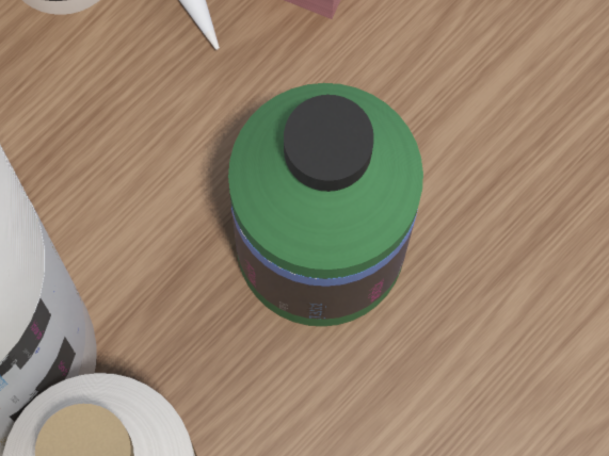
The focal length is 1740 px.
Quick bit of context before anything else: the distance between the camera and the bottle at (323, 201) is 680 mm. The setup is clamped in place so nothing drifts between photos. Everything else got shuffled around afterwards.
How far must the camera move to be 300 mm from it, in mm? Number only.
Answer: 380
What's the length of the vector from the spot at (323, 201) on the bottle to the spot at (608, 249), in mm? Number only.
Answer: 198
